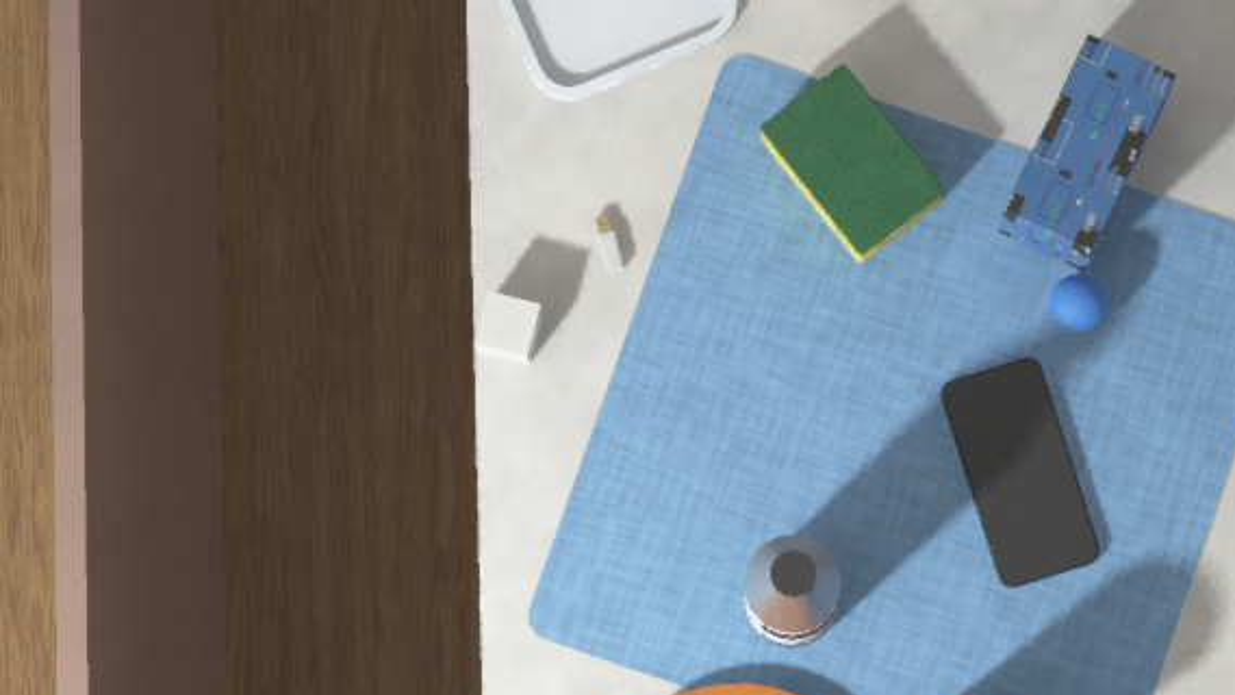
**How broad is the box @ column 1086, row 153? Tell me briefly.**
roughly 6 cm

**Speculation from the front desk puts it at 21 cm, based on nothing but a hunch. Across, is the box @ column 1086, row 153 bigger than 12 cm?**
nope

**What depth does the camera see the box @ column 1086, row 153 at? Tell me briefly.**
Somewhere near 315 cm.

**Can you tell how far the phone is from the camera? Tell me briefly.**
It's roughly 319 cm from the lens.

